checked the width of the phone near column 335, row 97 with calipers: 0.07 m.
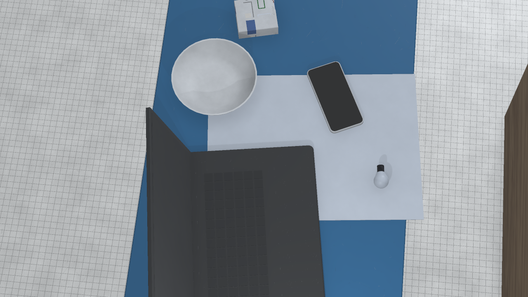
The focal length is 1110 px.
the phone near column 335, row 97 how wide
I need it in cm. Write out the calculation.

Real size ≈ 7.0 cm, as given
No estimate is needed, so the answer is 7.0 cm.
